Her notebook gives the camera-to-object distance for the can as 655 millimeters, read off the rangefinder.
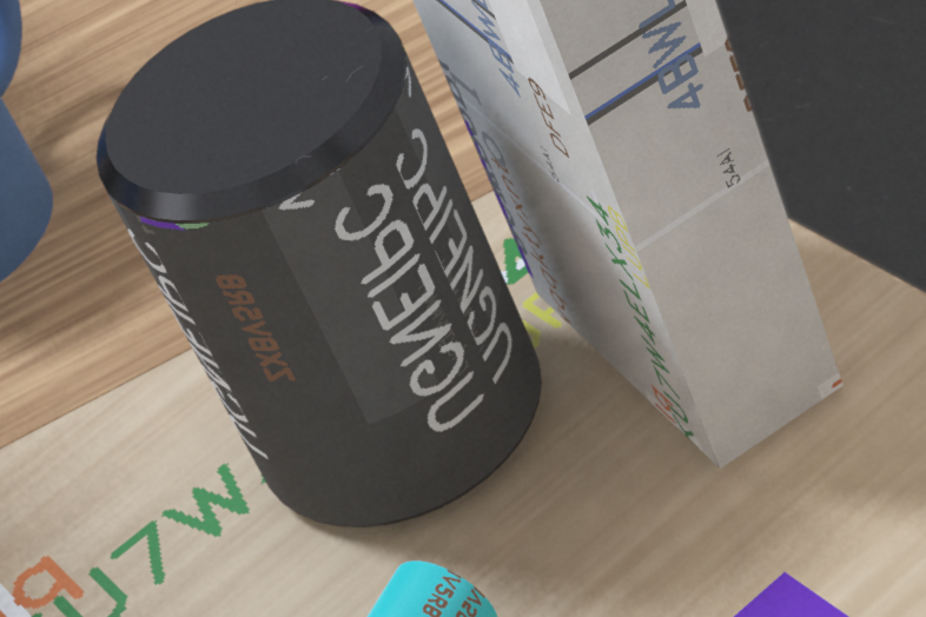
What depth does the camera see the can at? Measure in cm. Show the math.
Distance: about 65.5 cm, as given
There's nothing to calculate: the depth is 65.5 cm.
